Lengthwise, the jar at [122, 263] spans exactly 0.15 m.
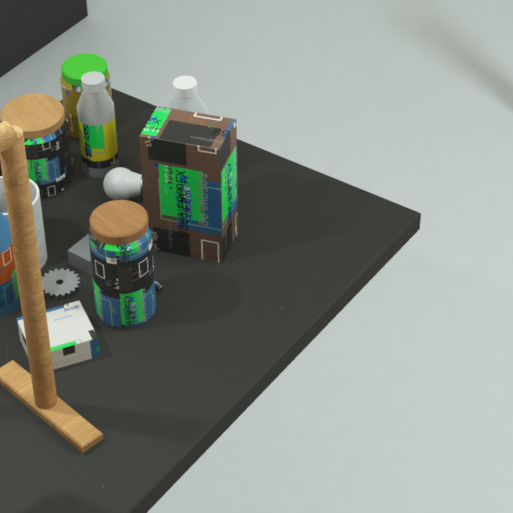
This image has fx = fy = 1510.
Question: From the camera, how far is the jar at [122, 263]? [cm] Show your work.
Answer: Real size ≈ 15.0 cm (given)
Endpoints: (117, 200), (126, 327)
Apparent size = √((126 - 117)² + (327 - 200)²) = 127 px
Distance = focal length × real size / apparent size = 1510 × 15.0 / 127 = 178.3 cm
